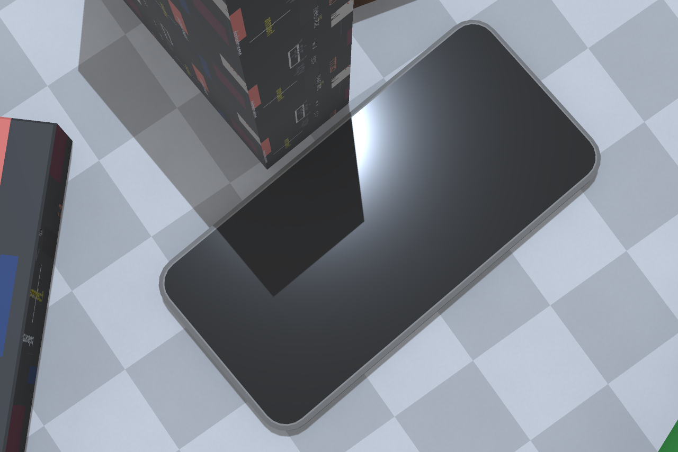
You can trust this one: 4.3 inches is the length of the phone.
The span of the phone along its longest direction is 4.3 inches.
